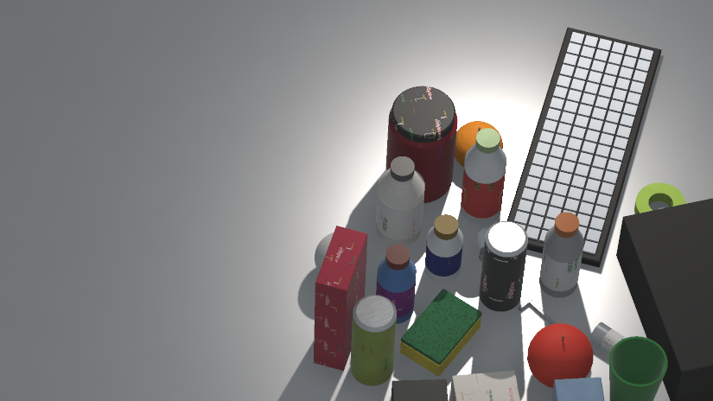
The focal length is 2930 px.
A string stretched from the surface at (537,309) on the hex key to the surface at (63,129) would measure 0.67 m.
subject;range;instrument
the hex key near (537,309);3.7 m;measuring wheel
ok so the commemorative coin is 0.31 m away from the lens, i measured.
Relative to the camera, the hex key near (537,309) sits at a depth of 3.7 m.
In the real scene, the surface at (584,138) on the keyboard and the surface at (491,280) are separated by 0.3 m, point to point.
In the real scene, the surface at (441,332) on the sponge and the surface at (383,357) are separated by 0.1 m, point to point.
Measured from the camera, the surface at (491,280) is 3.65 m away.
